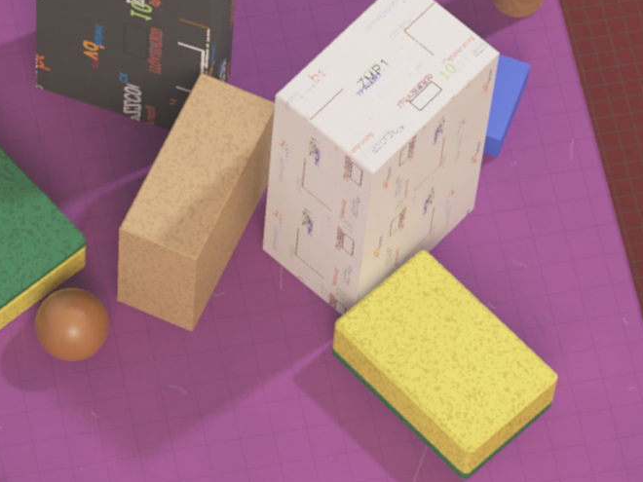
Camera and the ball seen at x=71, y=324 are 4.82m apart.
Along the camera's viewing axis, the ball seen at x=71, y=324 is 4.82m out.
